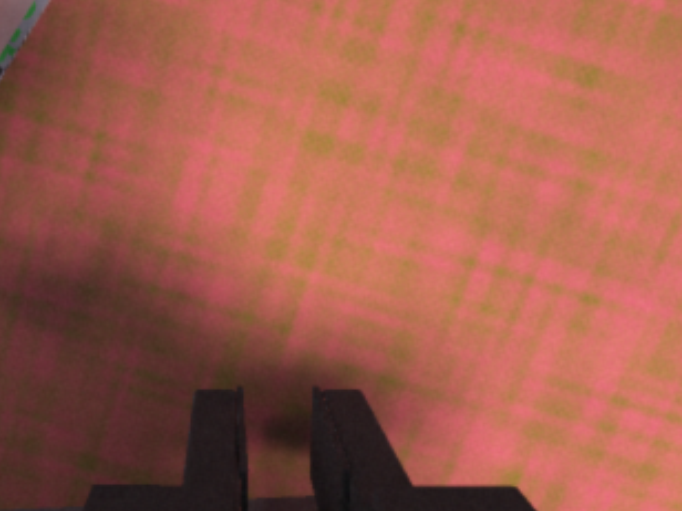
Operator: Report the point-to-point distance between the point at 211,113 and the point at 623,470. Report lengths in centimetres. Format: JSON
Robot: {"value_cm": 11.3}
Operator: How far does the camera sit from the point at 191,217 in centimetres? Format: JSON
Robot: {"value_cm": 10.3}
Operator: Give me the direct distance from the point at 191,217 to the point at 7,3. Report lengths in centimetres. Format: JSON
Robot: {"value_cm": 5}
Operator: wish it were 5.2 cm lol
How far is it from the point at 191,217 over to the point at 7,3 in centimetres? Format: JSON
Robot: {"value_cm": 5}
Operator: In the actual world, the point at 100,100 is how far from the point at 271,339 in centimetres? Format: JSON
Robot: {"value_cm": 5.8}
